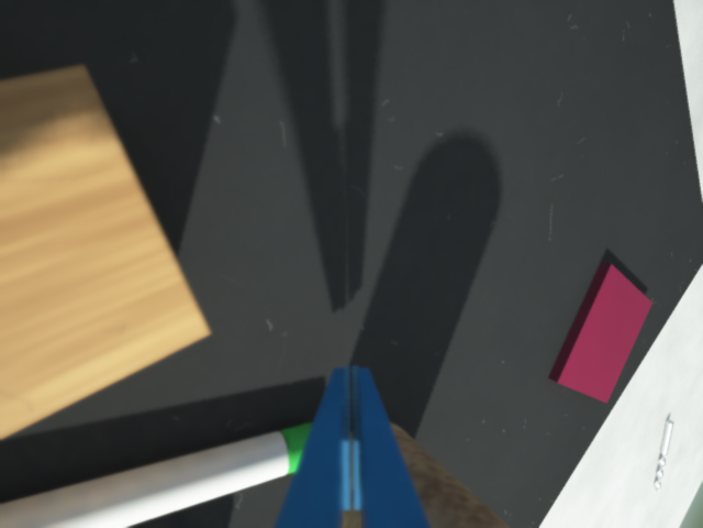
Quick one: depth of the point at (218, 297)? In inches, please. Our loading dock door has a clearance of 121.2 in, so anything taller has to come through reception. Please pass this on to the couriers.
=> 3.9
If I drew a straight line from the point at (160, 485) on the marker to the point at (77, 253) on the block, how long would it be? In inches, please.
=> 2.7
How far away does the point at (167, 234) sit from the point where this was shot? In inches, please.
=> 3.5
